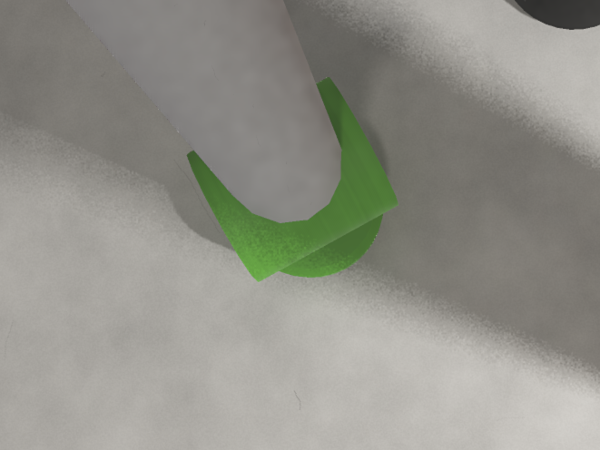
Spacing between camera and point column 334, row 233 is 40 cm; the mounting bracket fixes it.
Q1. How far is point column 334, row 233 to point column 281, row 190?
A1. 5.8 cm

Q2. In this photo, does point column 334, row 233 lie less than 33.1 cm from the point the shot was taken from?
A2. No

